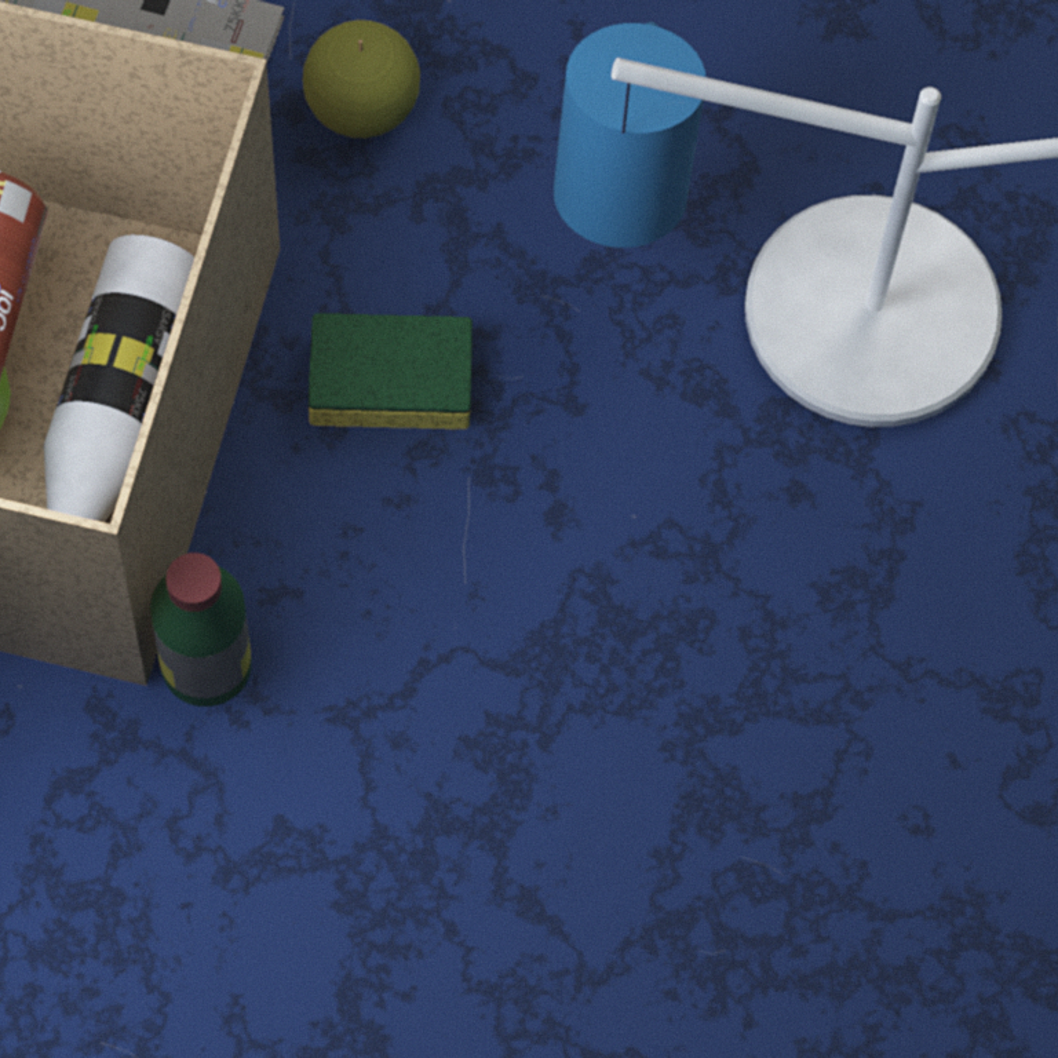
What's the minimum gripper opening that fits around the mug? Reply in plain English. The physical width of the mug comes out to 0.08 m.
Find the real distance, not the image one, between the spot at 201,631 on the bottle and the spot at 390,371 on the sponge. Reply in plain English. A straight line from the spot at 201,631 on the bottle to the spot at 390,371 on the sponge would be 0.24 m long.
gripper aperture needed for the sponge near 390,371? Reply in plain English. For the sponge near 390,371, the width is 0.07 m.
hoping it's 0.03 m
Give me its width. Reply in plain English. The true width of the sponge near 390,371 is 0.07 m.
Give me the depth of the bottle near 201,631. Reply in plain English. The bottle near 201,631 sits 1.87 m from the camera.
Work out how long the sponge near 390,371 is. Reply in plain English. The true length of the sponge near 390,371, not its pixel size, is 0.1 m.
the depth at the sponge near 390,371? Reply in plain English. The range from the camera to the sponge near 390,371 is 2.02 m.
